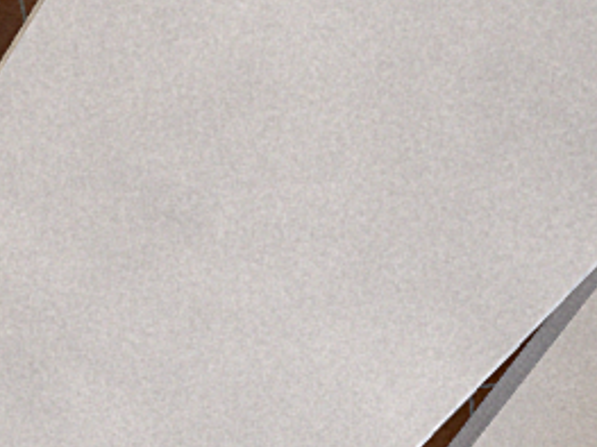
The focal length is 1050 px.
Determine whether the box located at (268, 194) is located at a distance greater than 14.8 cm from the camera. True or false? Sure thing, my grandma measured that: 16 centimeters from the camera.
true

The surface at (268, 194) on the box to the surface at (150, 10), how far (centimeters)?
3.2 cm

